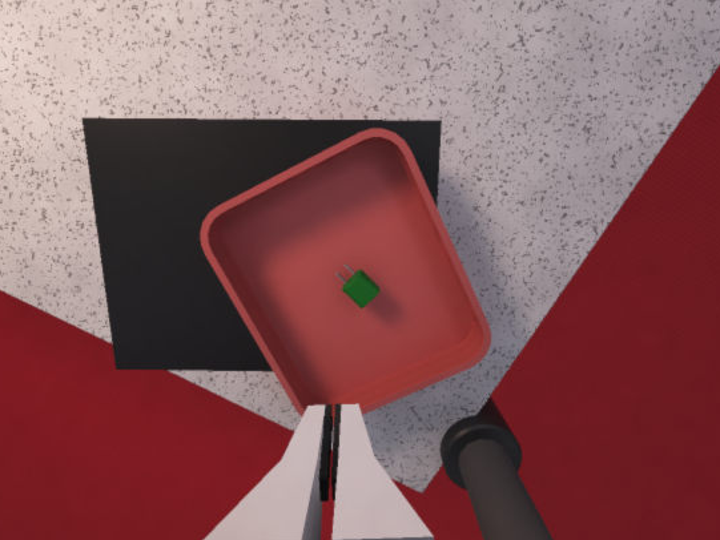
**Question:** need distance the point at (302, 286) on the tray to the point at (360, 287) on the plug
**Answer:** 6.6 centimeters

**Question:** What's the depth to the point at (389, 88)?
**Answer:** 37.6 centimeters

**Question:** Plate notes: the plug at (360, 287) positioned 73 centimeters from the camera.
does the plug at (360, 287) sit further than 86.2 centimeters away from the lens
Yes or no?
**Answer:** No

